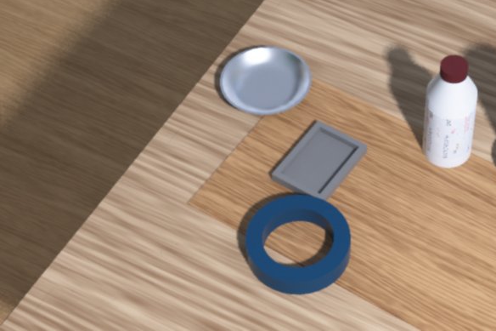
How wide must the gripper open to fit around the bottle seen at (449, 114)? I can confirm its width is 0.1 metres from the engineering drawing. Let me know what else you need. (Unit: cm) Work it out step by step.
True span: about 10.0 cm (from the question)
Answer: 10.0 cm
